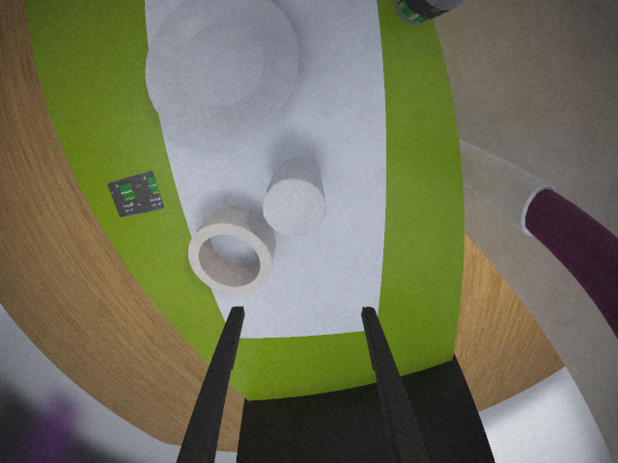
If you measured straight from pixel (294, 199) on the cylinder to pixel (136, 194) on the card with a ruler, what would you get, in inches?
9.1 inches or so.
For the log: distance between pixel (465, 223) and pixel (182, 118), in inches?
About 37.4 inches.
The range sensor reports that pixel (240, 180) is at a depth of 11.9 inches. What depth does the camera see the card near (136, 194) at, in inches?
Depth: 12 inches.
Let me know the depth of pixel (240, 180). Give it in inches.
11.9 inches, going by the figure you gave.
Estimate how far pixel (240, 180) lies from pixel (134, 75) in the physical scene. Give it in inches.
Straight line: 7.6 inches.
